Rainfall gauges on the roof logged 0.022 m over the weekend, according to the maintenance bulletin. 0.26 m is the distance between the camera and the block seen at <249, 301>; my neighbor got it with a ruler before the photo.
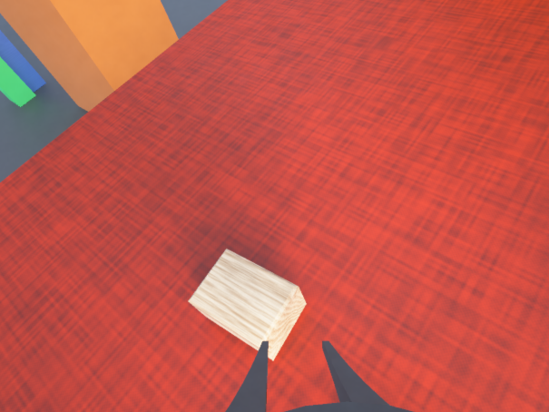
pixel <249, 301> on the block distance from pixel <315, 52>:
0.347 m
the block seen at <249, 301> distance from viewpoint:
0.26 m
